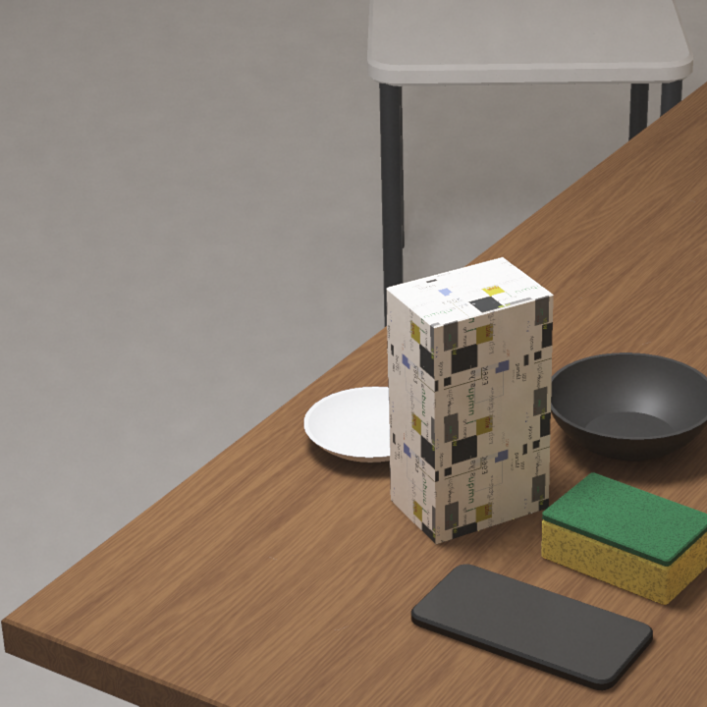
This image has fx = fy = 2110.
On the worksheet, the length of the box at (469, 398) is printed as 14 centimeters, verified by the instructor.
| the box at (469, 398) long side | 14 centimeters |
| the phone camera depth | 103 centimeters |
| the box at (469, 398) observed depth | 107 centimeters |
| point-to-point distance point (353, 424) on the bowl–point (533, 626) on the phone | 22 centimeters |
